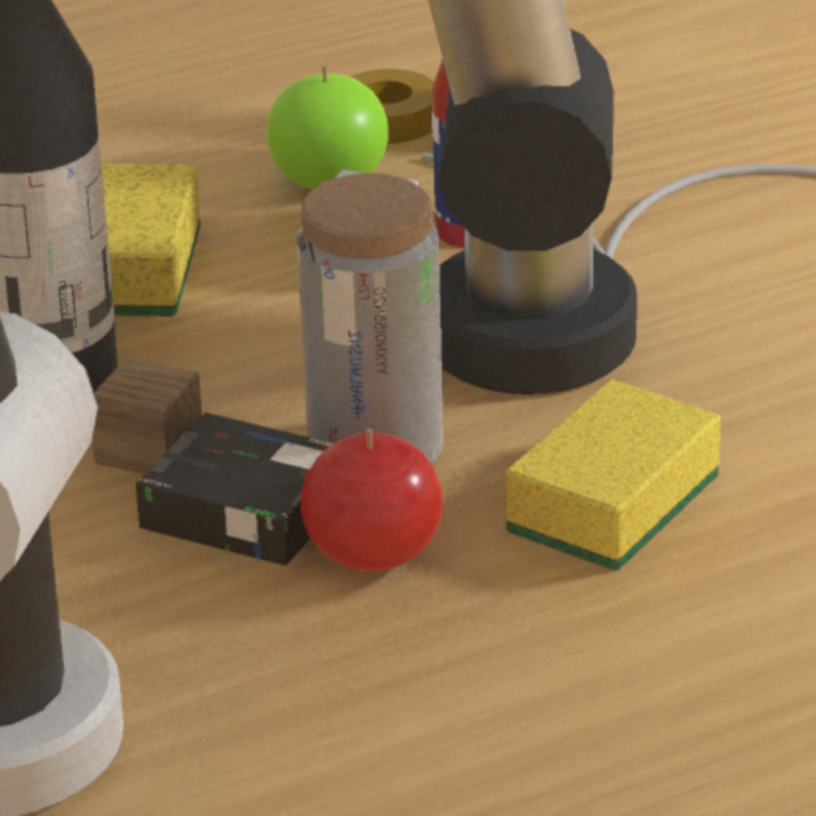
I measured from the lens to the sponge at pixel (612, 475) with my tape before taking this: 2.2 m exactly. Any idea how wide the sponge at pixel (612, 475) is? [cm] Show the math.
Depth = 220.0 cm (from the question)
Edge pixels: (563, 420), (662, 526)
Apparent size = sqrt((662 - 563)**2 + (526 - 420)**2) = 145 px
Focal length ~ 3220 px
True size = depth * apparent size / focal length = 220.0 * 145 / 3220 = 9.9 cm
